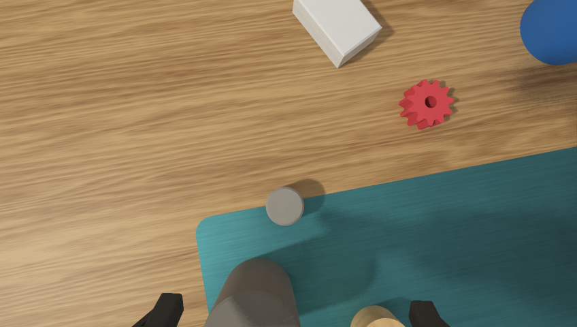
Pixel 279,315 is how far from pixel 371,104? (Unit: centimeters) 16.7 cm
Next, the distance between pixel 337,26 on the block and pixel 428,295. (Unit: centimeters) 20.4 cm
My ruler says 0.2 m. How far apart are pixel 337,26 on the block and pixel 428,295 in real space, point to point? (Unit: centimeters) 20 cm
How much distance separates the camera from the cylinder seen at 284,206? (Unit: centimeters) 22.3 cm
